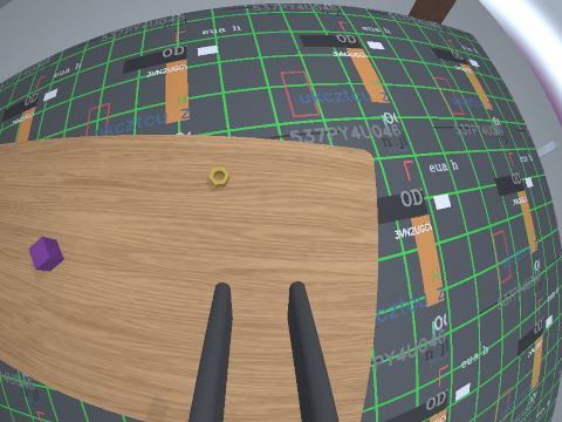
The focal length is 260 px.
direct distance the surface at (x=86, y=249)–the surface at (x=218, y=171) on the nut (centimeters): 18.3
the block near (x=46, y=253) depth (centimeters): 20.9
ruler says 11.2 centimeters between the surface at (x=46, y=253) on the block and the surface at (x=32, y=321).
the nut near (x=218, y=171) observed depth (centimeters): 27.8
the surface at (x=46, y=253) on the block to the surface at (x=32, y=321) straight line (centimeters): 11.2
